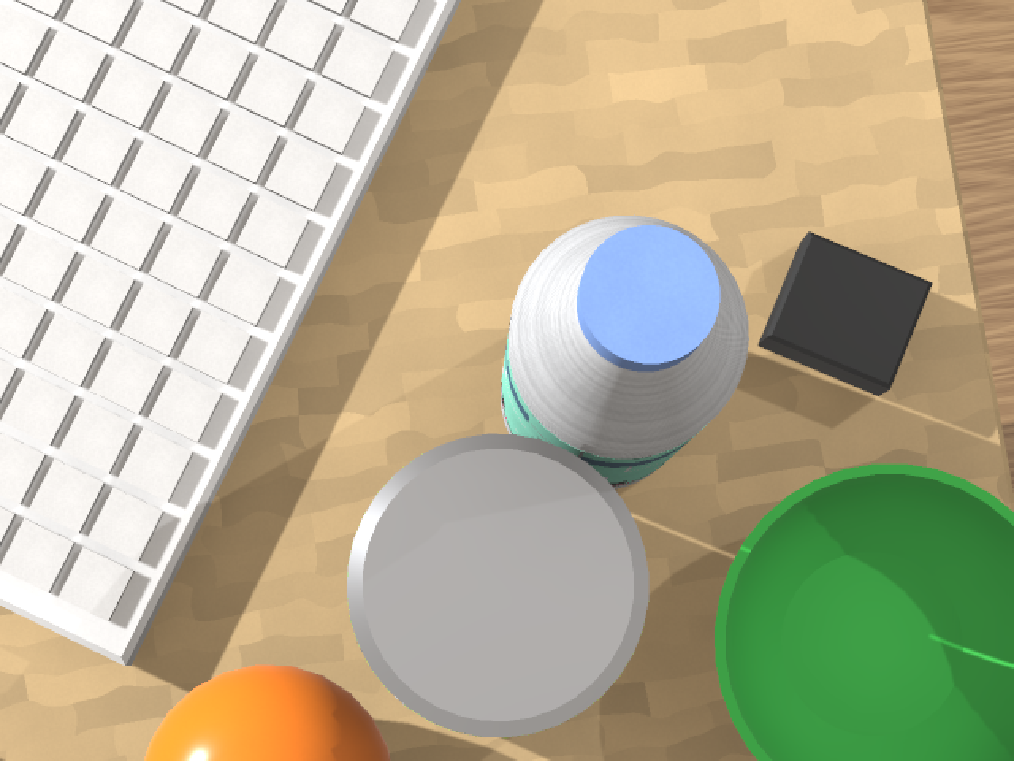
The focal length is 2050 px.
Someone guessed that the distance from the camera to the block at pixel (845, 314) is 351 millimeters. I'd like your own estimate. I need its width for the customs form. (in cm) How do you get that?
Depth ≈ 59.9 cm
Endpoints: (782, 288), (908, 340)
Apparent size = √((908 - 782)² + (340 - 288)²) = 136 px
Actual size = depth × apparent size / focal length = 59.9 × 136 / 2050 = 4.0 cm
